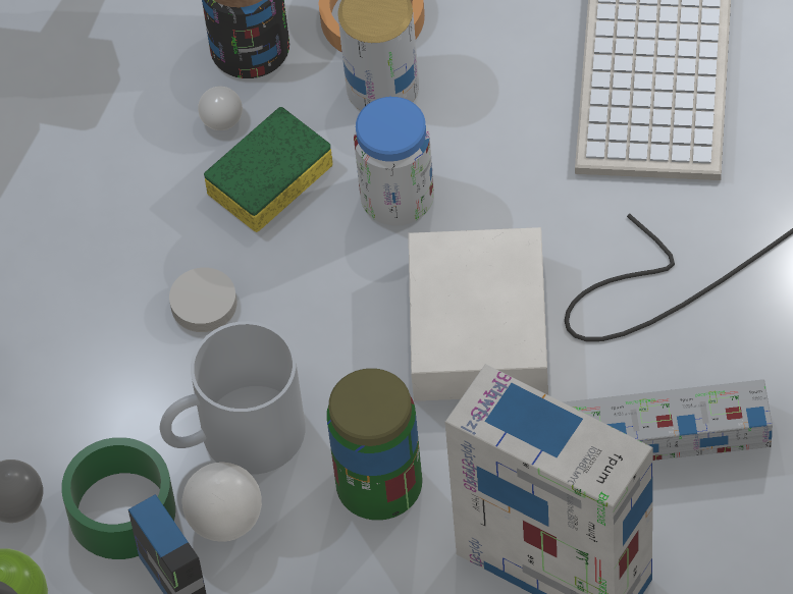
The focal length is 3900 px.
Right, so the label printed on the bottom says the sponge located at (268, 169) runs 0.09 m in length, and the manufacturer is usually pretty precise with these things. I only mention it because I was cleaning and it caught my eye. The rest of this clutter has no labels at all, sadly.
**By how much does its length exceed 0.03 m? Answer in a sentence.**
Going by the figure you gave, it's 0.06 m.

